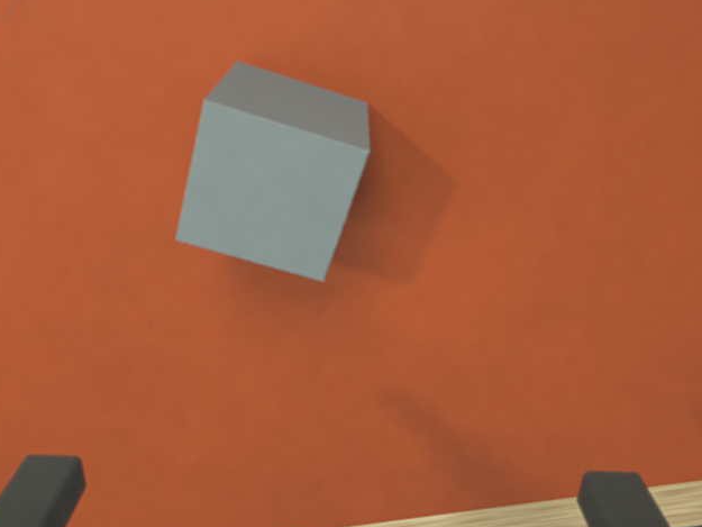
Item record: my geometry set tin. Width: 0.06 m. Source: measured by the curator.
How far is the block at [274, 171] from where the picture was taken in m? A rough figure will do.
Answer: 0.16
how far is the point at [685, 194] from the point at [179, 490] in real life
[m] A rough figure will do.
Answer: 0.25
